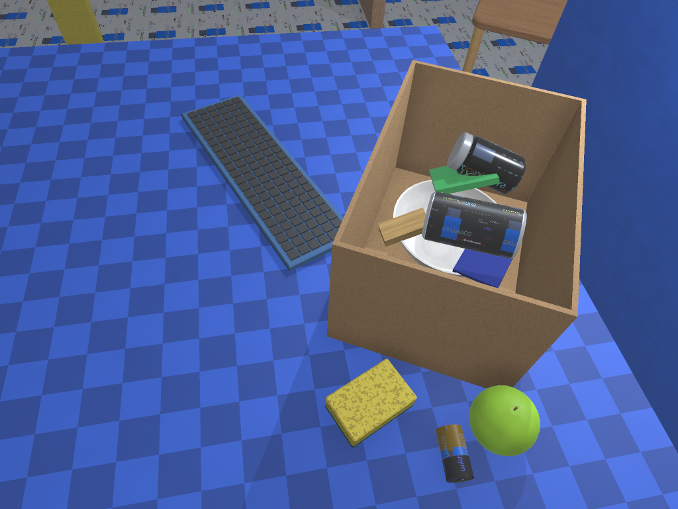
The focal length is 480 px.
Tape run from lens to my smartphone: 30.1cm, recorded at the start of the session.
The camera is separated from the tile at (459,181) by 72.8cm.
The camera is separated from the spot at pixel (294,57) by 111.2cm.
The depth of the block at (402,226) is 68.3cm.
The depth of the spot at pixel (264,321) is 70.7cm.
